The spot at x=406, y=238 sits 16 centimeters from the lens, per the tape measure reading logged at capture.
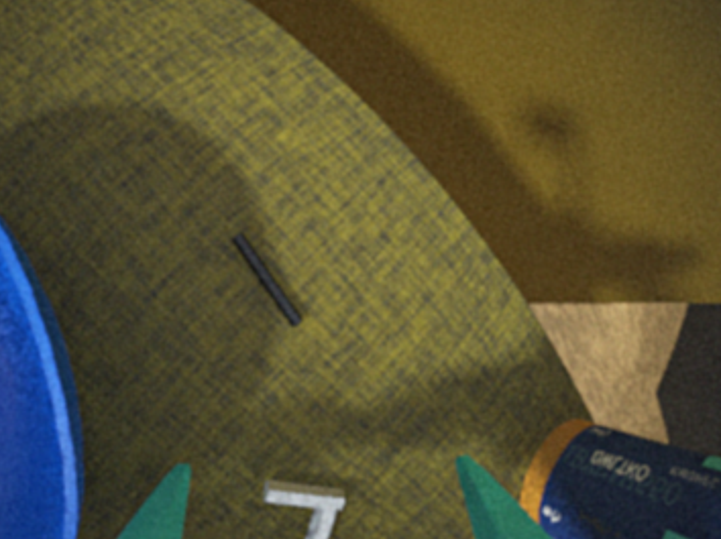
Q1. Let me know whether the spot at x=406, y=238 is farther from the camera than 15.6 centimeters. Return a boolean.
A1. true

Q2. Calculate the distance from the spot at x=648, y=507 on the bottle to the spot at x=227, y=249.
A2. around 20.4 centimeters

